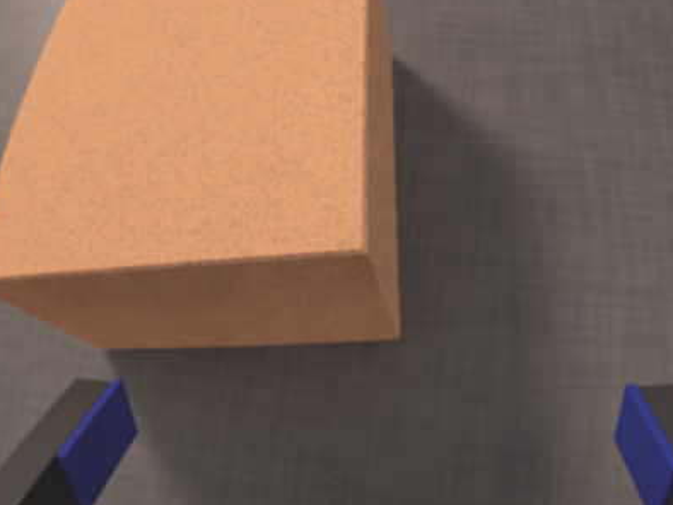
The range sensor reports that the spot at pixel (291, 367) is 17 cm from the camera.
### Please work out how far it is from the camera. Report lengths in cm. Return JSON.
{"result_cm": 17}

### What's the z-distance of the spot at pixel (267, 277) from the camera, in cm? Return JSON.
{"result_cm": 11.9}

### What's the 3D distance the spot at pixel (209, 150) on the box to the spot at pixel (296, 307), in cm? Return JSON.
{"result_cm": 4.3}

